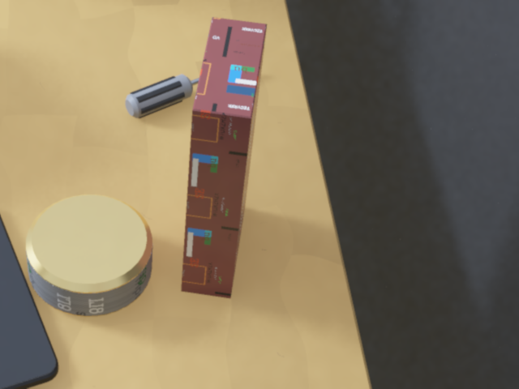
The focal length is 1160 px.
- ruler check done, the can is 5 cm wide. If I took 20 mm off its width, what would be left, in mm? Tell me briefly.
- That would be 30 mm.
